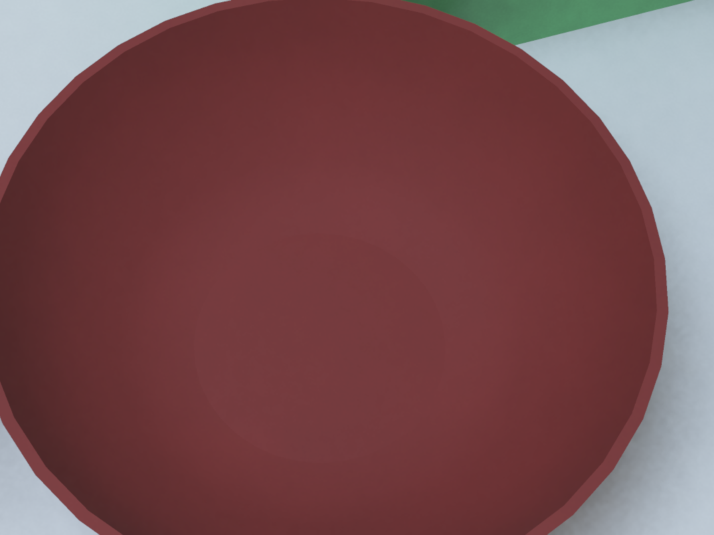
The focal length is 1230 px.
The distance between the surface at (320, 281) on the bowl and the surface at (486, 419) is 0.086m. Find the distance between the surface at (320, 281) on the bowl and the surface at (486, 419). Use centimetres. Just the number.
8.6
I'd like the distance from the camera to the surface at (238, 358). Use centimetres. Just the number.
46.4
